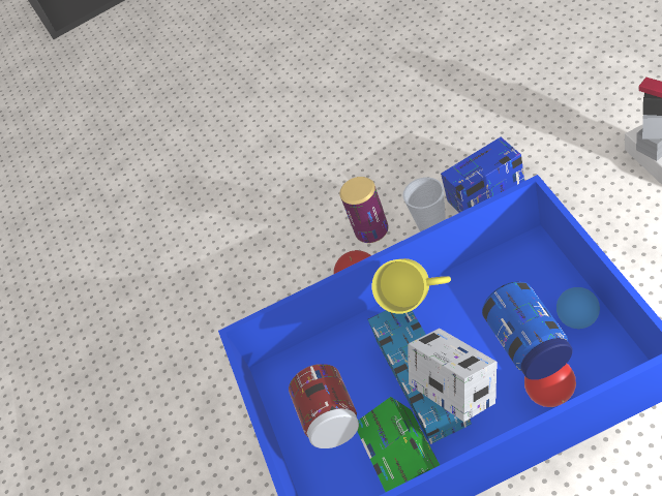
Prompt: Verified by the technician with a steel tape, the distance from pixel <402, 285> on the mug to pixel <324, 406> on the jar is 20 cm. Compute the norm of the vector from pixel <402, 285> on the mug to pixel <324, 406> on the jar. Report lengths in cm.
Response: 20 cm.

